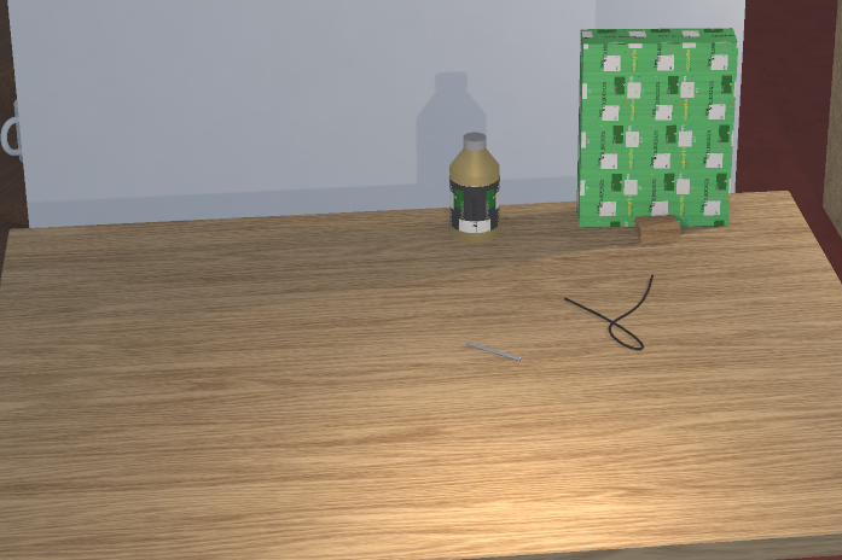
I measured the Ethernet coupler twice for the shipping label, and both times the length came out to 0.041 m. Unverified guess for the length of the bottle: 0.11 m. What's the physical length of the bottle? Estimated 0.15 m.
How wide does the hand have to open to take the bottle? The bottle: about 0.06 m.
